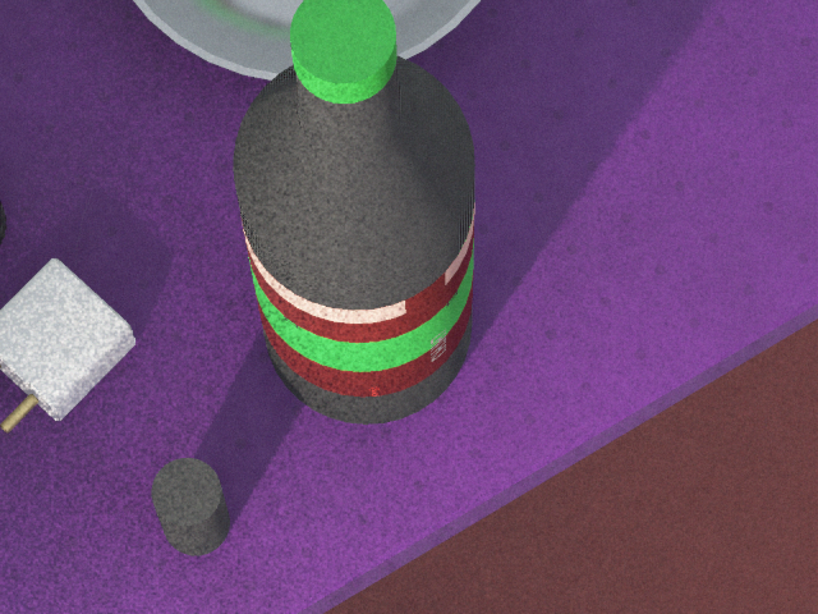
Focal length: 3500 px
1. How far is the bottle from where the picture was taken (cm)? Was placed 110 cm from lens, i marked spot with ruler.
The camera is 110 cm from the bottle.
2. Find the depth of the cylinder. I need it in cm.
The camera is 124.7 cm from the cylinder.
